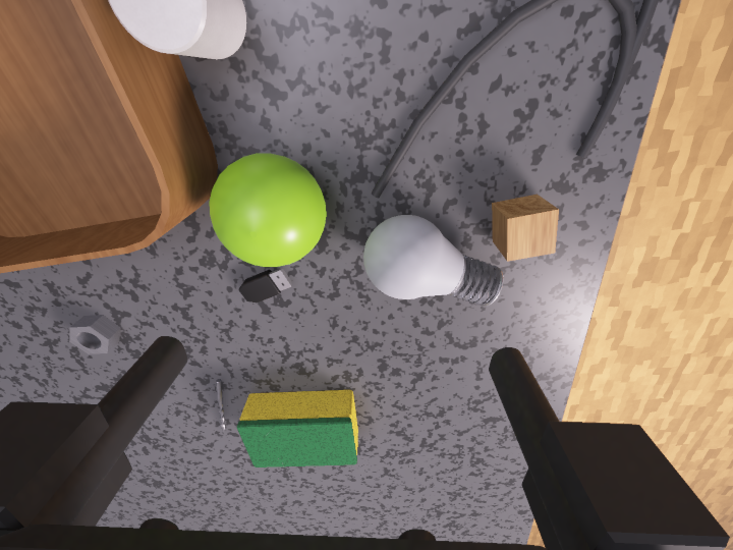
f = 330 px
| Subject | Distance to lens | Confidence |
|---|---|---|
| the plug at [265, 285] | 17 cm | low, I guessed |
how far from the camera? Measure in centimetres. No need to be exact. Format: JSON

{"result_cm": 21}

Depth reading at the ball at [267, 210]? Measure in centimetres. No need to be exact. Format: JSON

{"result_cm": 14}

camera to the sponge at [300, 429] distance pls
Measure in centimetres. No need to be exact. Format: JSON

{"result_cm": 25}

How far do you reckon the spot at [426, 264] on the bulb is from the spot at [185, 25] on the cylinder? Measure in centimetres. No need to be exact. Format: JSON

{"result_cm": 13}

